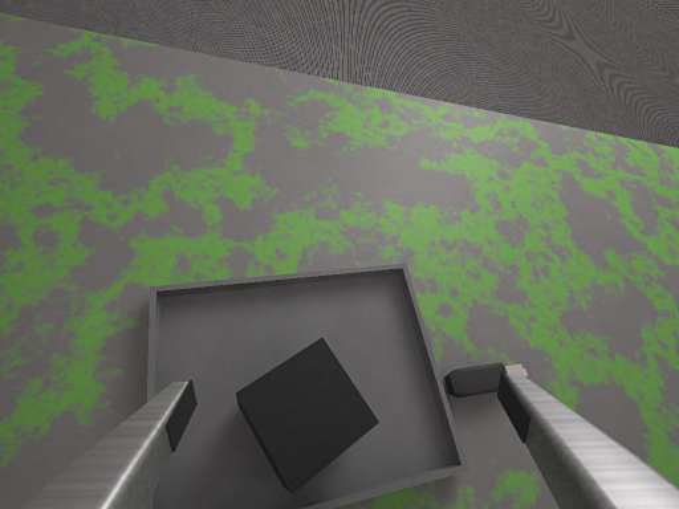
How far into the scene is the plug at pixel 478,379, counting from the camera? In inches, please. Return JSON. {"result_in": 9.2}
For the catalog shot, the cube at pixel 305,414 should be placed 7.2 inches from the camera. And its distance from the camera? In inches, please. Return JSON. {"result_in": 6.6}
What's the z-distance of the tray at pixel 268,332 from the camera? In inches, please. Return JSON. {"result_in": 9}
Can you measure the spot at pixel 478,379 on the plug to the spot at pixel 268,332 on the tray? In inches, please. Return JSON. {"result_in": 5.3}
